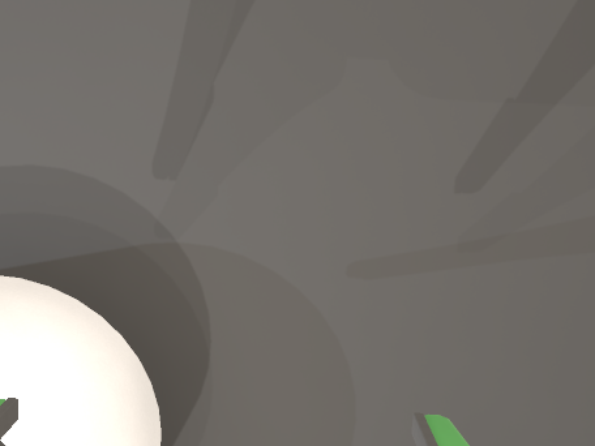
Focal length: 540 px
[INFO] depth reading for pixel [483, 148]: 16 centimetres
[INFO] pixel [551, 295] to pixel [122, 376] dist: 13 centimetres
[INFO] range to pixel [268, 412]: 17 centimetres
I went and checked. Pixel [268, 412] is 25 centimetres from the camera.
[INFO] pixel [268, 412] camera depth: 25 centimetres
